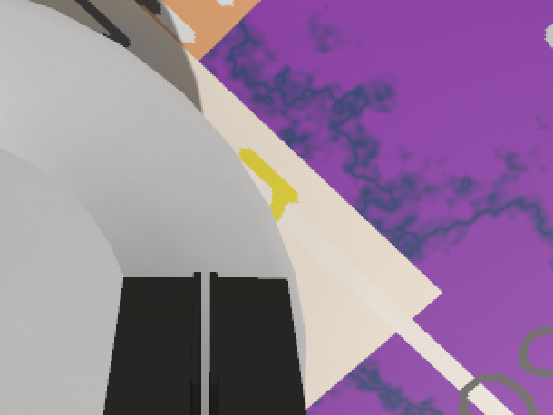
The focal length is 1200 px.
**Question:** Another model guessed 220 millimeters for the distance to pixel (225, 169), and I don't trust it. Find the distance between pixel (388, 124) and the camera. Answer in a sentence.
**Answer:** The camera sees pixel (388, 124) at a depth of 217 millimeters.

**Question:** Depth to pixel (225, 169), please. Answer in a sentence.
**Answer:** Measured from the camera, pixel (225, 169) is 197 millimeters away.

